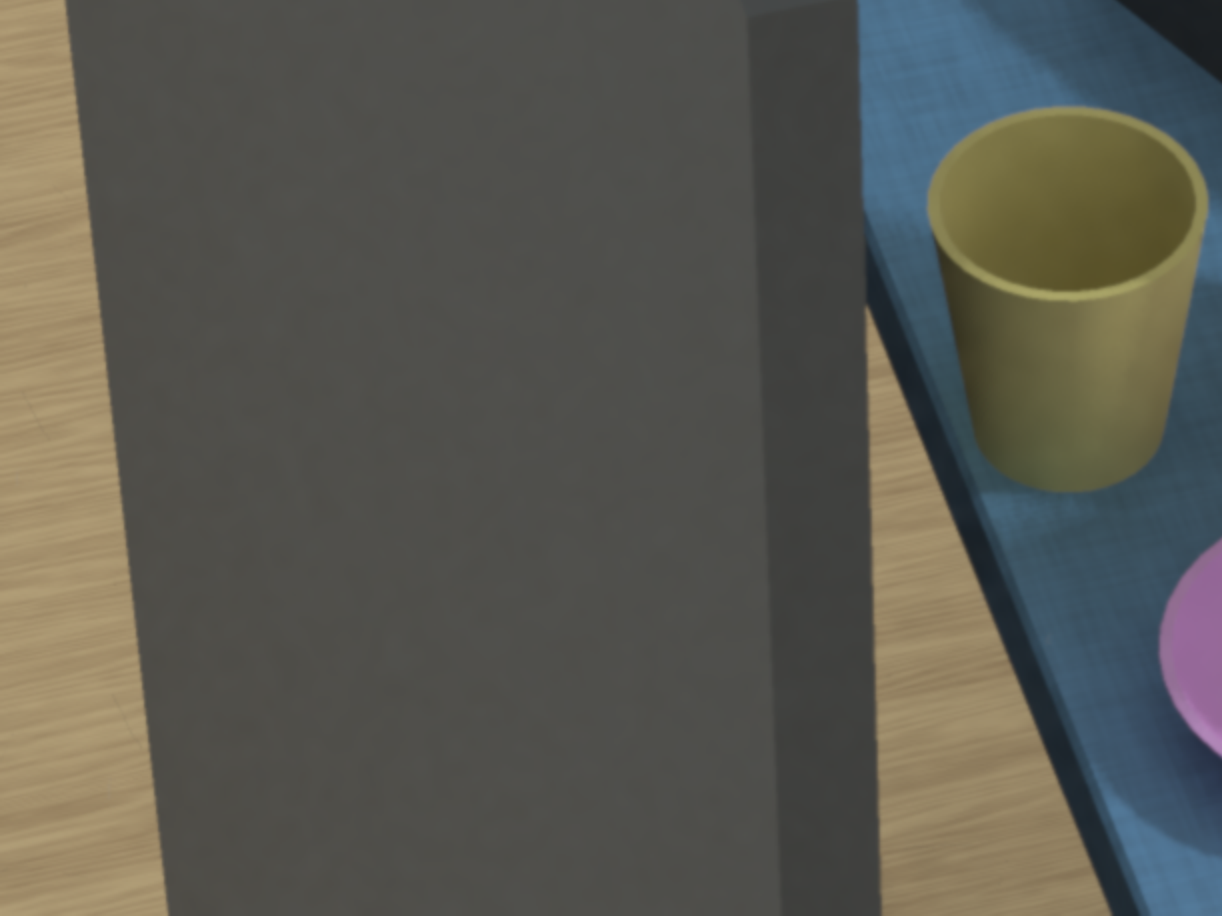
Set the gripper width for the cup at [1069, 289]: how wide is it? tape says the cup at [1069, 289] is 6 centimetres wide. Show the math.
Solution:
Real size = 6.0 cm (as stated)
There's nothing to calculate: the width is 6.0 cm.
